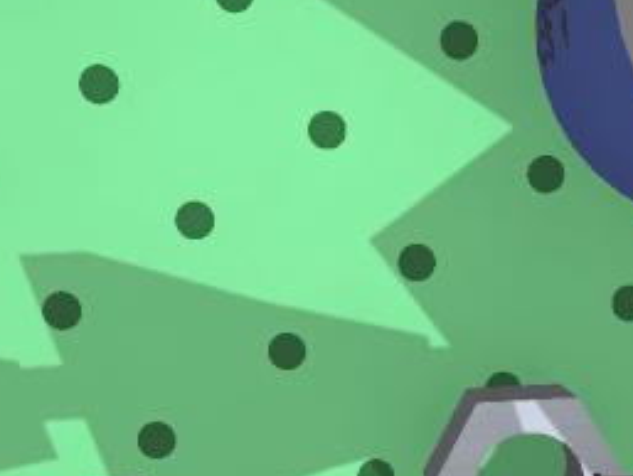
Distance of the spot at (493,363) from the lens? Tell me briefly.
Depth: 0.208 metres.
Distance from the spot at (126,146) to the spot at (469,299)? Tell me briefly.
Just about 0.071 metres.
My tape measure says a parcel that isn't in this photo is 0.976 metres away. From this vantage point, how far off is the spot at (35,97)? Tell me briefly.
0.209 metres.
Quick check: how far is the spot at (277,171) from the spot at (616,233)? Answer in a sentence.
My estimate is 0.067 metres.
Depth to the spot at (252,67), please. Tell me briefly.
Estimated at 0.208 metres.
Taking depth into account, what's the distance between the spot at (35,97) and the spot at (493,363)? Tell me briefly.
Looks like 0.099 metres.
